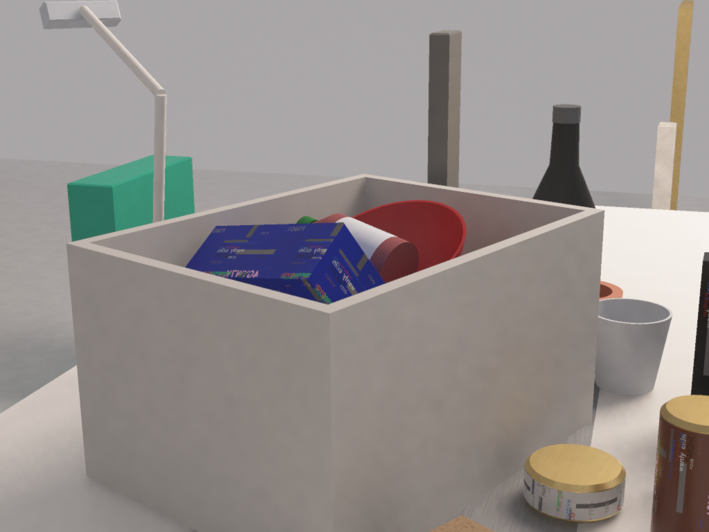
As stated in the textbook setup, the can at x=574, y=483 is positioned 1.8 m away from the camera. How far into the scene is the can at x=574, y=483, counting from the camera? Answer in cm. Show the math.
Depth = 180.0 cm, as given
There's nothing to calculate: the depth is 180.0 cm.
